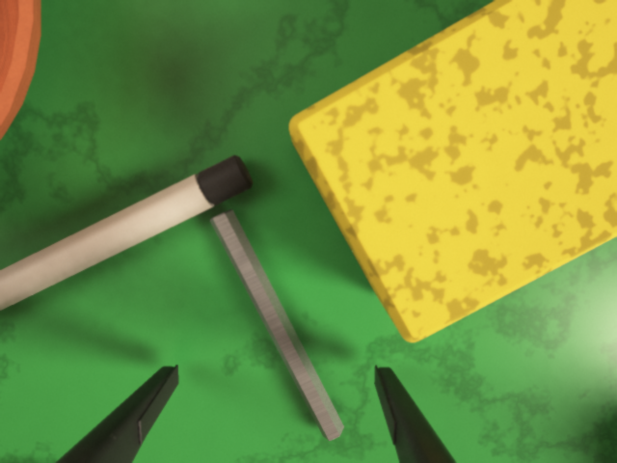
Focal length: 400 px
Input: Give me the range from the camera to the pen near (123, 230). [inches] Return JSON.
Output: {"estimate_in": 4.5}
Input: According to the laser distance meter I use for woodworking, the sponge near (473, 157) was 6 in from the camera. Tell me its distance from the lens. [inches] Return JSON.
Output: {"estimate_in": 6}
